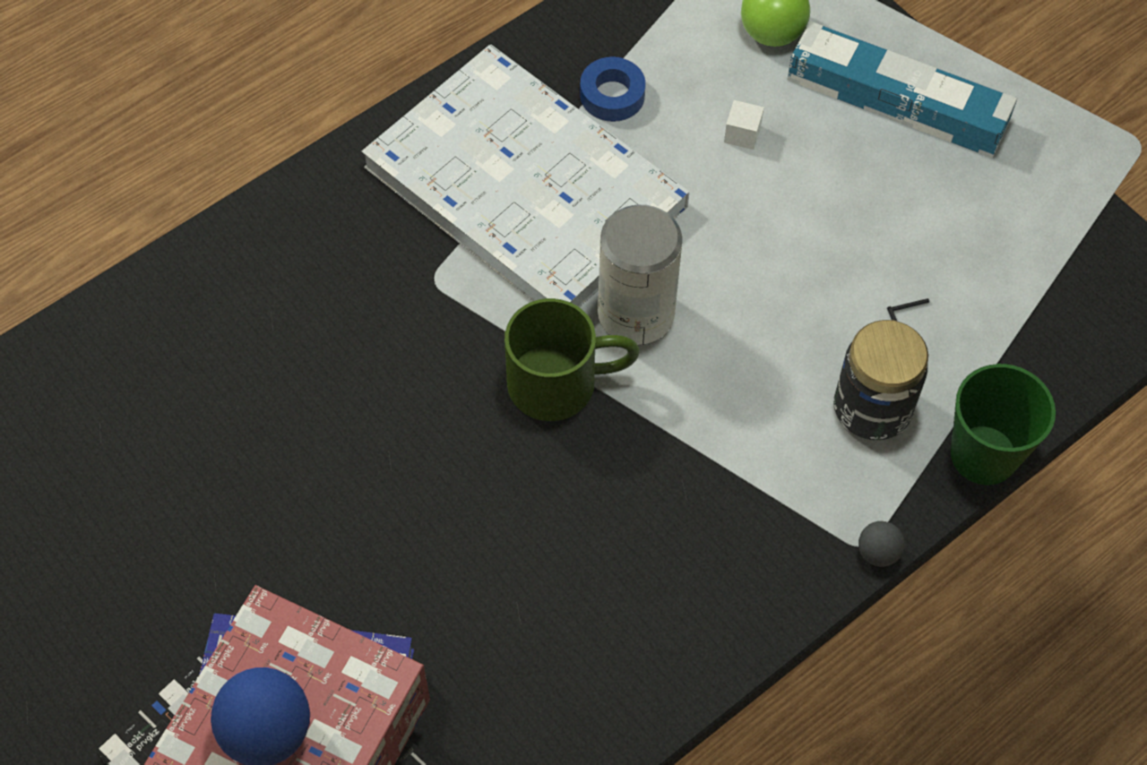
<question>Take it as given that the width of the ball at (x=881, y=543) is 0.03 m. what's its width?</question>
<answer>0.03 m.</answer>
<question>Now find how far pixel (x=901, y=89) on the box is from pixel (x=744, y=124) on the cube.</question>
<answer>Approximately 0.13 m.</answer>
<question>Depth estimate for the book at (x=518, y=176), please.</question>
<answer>Approximately 1.4 m.</answer>
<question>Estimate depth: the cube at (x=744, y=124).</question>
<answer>Approximately 1.42 m.</answer>
